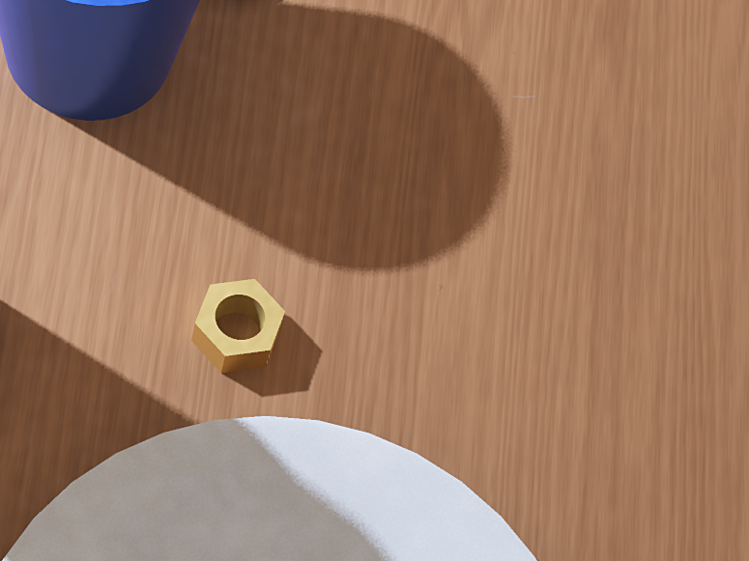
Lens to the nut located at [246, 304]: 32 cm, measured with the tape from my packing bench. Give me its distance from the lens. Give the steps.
Depth = 32.0 cm, as given
So the depth is 32.0 cm.
